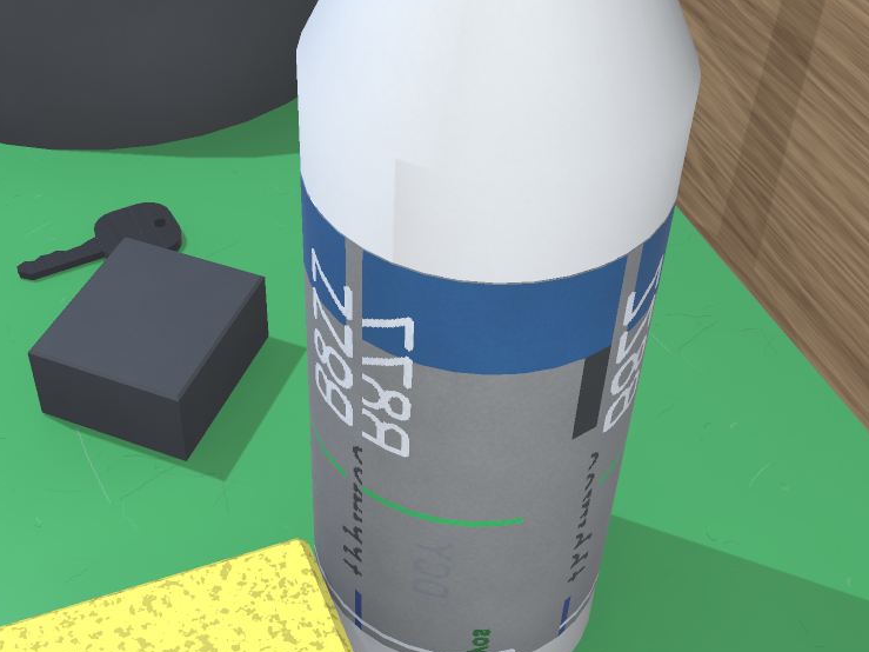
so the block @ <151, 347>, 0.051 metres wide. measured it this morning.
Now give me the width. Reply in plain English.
0.051 metres wide.
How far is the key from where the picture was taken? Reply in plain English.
It's 0.394 metres away.
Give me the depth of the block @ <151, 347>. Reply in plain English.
0.329 metres from the camera.
